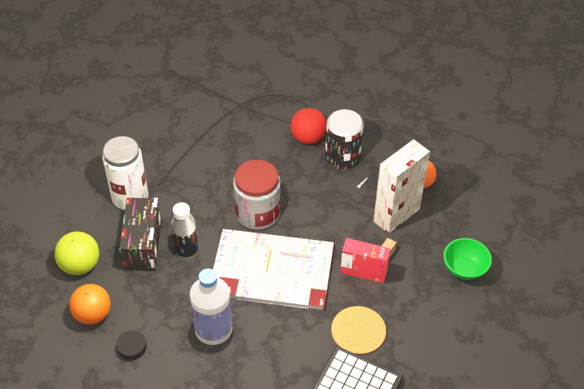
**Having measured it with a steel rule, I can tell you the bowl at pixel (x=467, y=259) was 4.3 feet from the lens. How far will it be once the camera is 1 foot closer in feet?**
That would be 3.3 feet.

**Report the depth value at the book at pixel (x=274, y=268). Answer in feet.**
4.2 feet.

